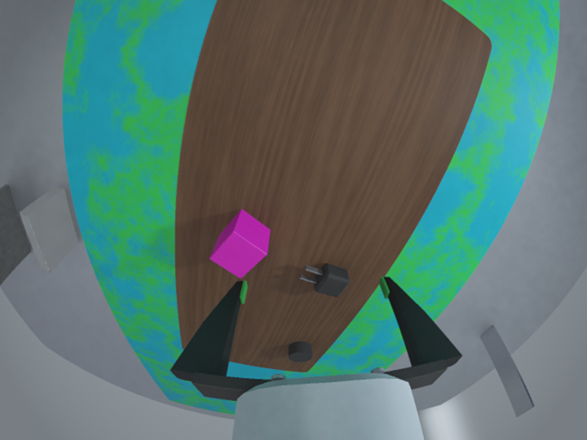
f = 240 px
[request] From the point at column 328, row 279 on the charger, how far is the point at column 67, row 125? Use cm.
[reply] 31.8 centimeters
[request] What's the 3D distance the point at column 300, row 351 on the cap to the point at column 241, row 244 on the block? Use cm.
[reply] 21.1 centimeters
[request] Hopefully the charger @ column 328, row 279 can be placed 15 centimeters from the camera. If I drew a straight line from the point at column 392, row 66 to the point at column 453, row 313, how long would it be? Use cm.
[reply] 190.7 centimeters
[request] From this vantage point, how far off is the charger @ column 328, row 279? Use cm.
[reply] 22.2 centimeters
